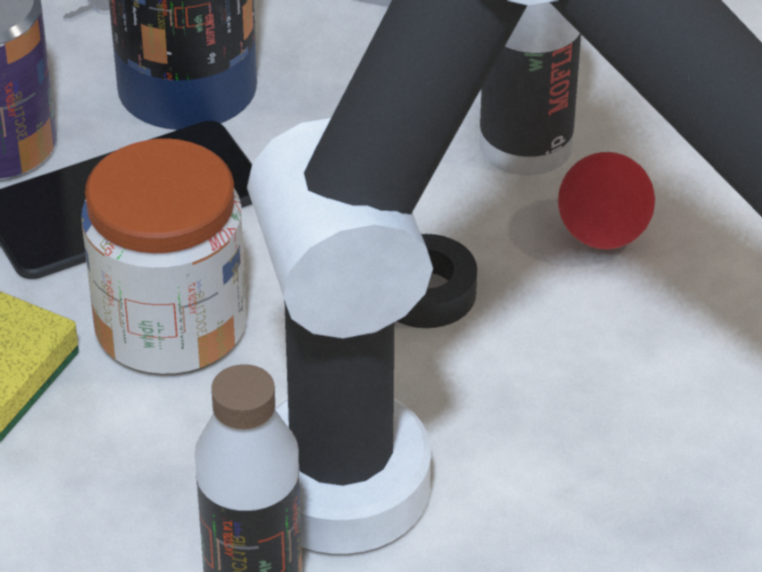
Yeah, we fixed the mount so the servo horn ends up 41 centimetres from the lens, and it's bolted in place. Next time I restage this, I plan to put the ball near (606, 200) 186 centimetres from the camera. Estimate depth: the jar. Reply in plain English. That's 130 centimetres.
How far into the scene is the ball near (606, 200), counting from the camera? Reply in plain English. Approximately 140.3 centimetres.
